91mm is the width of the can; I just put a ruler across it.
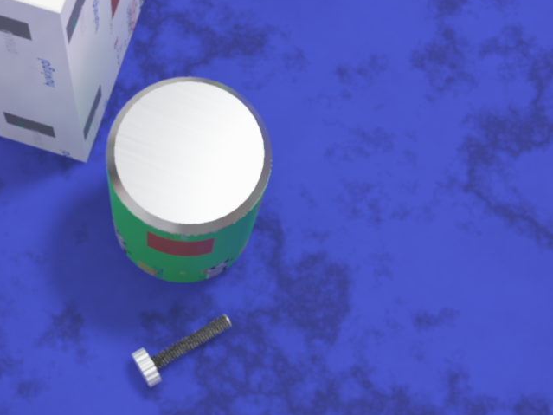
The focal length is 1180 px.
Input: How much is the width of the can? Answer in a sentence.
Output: The can measures 91mm across.
